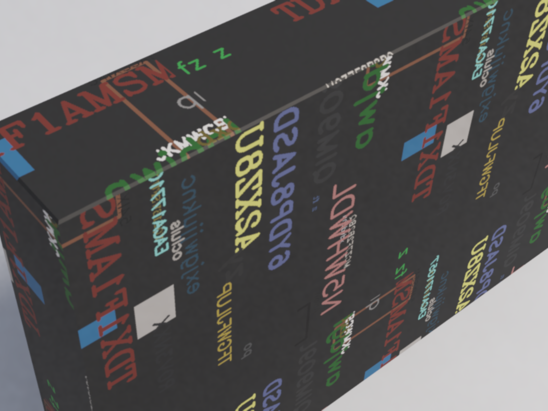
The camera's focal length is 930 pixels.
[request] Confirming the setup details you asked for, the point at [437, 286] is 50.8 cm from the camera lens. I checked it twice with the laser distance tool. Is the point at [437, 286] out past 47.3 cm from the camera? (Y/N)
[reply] Y.
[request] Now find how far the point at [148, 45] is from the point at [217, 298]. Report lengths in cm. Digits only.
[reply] 41.1
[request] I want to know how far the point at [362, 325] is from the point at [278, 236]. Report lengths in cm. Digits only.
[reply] 12.1
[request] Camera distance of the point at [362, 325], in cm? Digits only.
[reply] 47.2
